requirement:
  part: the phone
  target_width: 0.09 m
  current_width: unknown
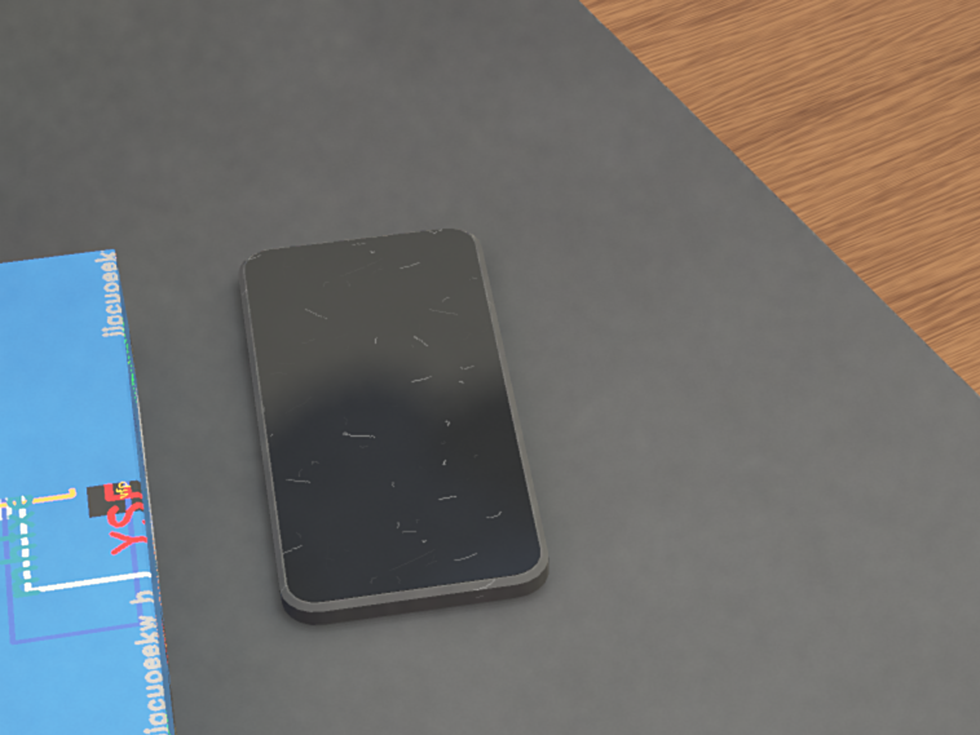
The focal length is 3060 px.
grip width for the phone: 0.071 m.
